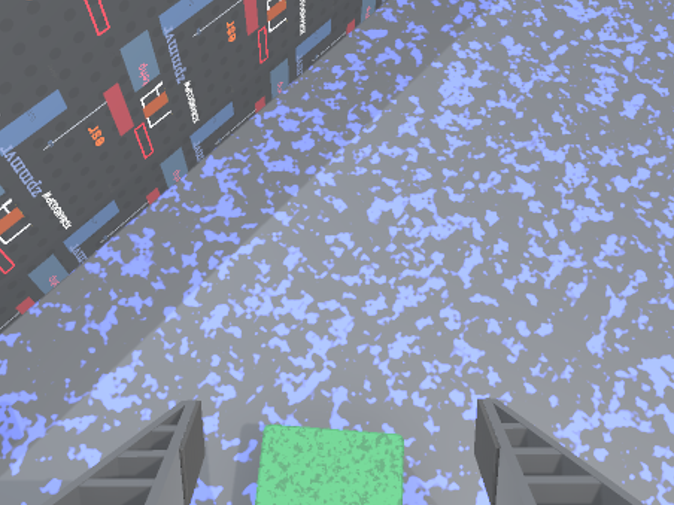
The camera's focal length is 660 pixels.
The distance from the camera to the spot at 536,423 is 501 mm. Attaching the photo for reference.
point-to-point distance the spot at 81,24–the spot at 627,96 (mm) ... 724
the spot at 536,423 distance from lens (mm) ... 501
